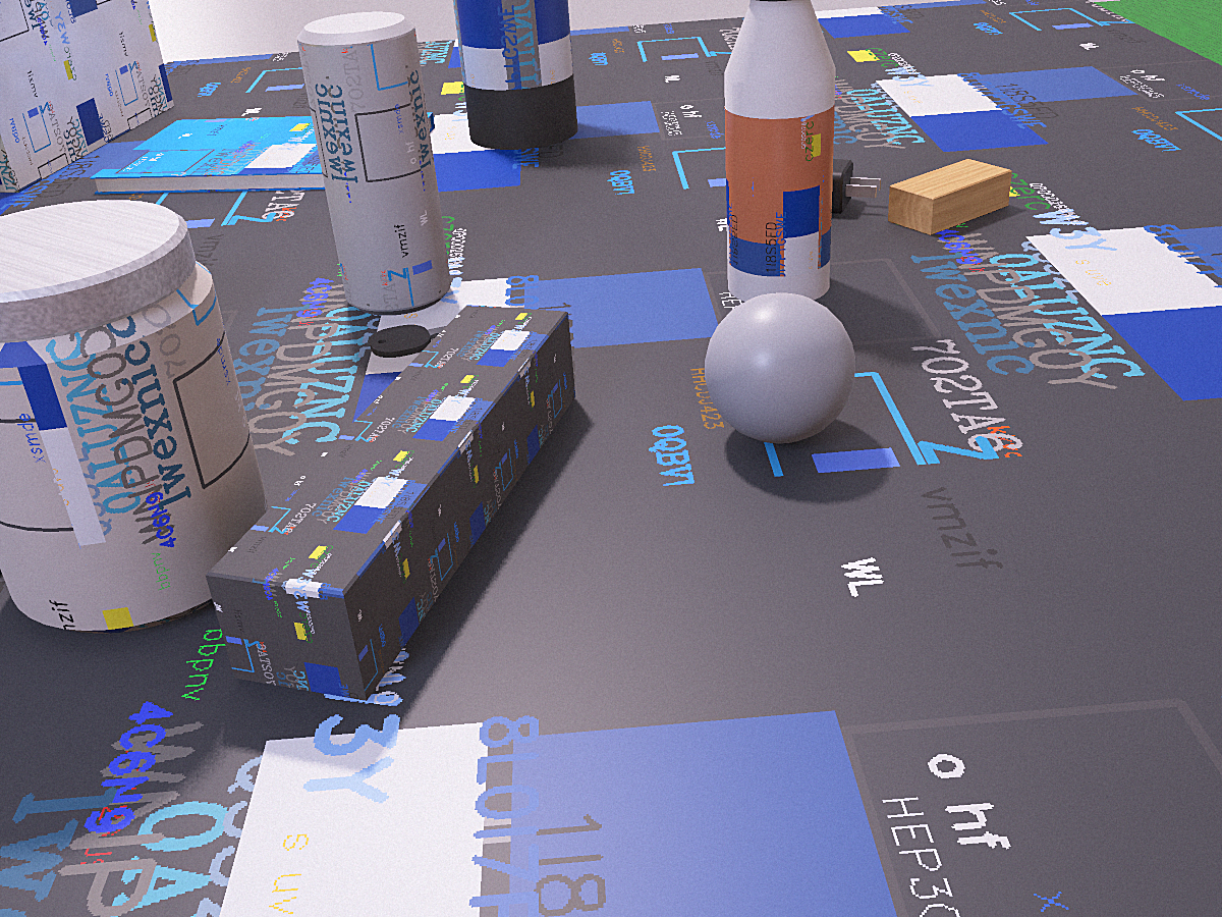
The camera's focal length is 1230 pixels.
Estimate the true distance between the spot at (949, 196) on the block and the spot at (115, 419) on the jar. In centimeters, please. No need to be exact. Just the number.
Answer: 45
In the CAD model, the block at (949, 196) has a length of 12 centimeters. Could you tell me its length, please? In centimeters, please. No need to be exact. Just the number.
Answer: 12
